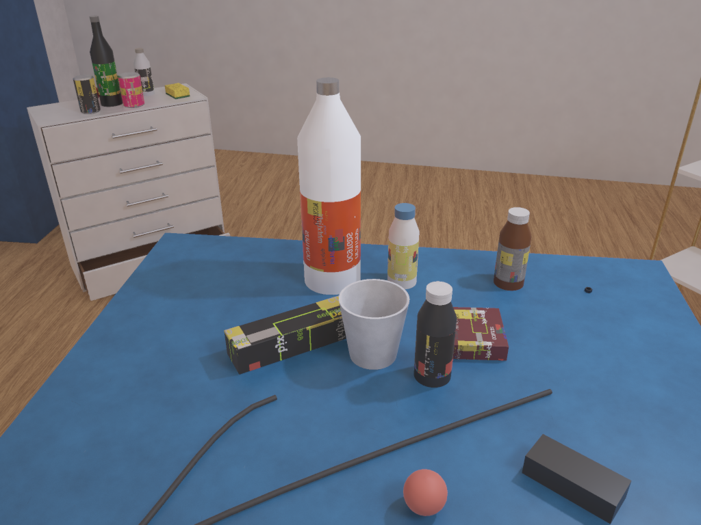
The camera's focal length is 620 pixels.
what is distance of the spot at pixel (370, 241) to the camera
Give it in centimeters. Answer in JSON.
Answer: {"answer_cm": 272.8}
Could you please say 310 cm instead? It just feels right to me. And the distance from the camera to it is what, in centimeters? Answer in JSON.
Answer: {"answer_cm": 272.8}
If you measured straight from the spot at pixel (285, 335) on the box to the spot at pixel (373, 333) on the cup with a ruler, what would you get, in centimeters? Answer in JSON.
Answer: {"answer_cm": 11.9}
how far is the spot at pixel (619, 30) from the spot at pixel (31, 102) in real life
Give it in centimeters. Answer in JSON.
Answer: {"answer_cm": 266}
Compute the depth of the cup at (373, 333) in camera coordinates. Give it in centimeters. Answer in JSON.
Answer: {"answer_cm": 75.1}
